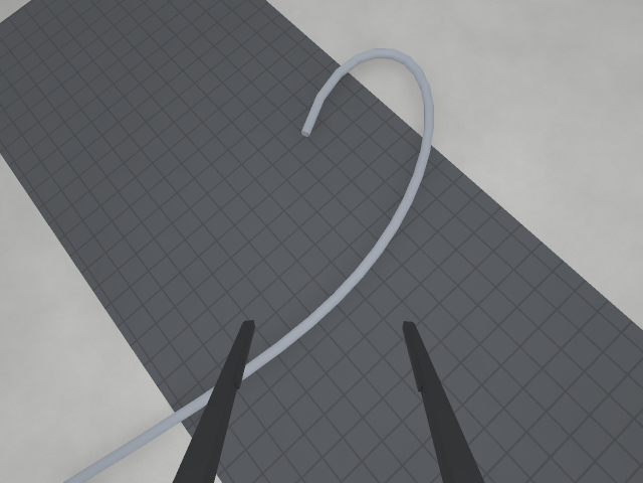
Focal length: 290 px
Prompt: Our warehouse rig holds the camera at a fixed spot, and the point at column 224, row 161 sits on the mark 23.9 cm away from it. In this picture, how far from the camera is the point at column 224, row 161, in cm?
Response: 23.9 cm

